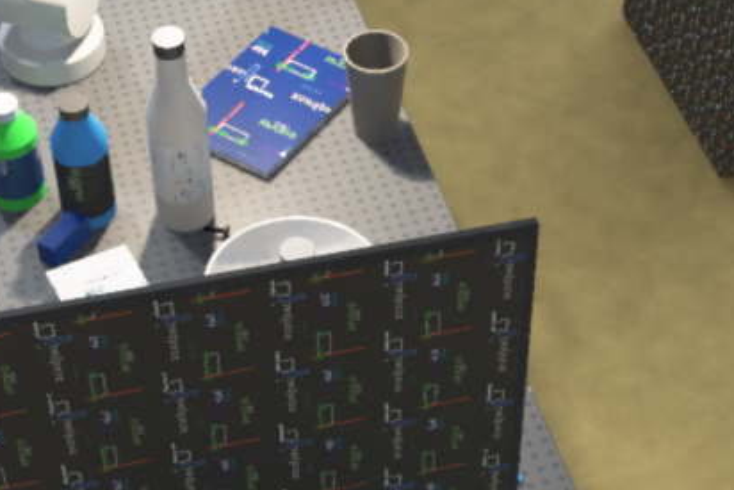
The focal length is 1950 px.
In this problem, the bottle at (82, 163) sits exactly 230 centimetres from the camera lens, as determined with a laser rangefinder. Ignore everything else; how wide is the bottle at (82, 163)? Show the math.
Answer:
Depth: about 230.0 cm (as stated)
Edges: (53, 165), (110, 156)
Span in pixels = sqrt((110 - 53)^2 + (165 - 156)^2) = 58 px
Actual span = depth * span in pixels / focal length = 230.0 * 58 / 1950 = 6.8 cm
